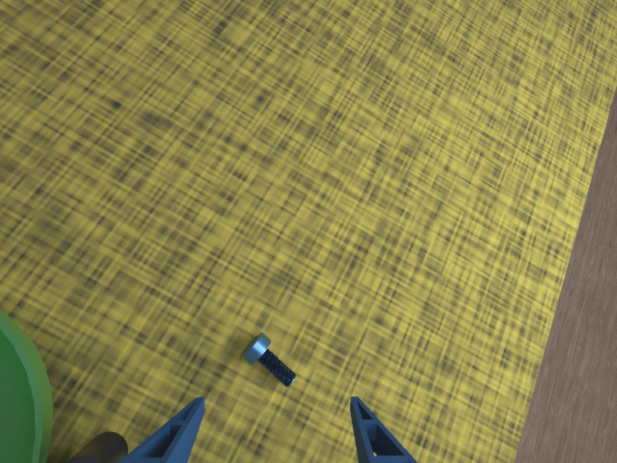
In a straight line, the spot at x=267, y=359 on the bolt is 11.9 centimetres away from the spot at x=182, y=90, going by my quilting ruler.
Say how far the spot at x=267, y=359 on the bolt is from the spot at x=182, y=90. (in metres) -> 0.119 m
